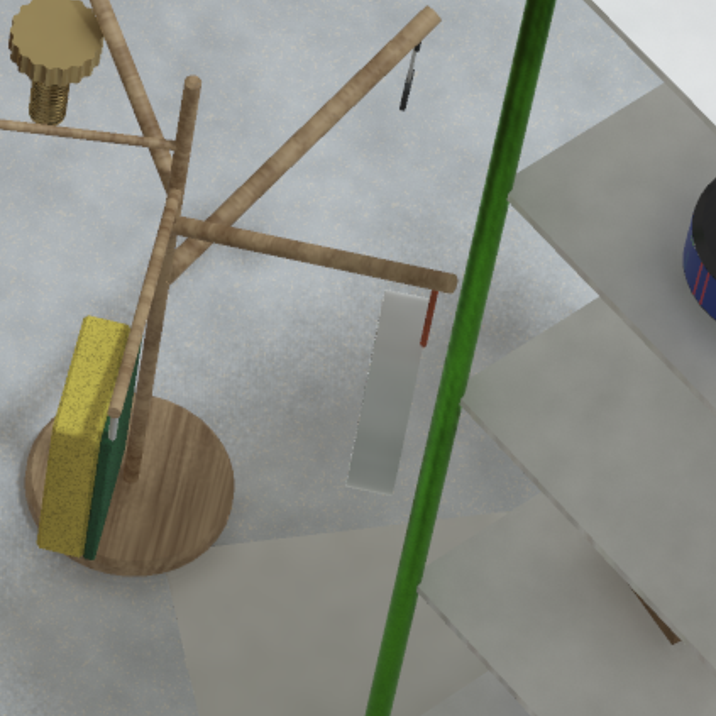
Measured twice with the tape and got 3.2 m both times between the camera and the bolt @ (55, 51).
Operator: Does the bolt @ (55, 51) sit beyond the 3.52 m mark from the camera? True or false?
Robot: false
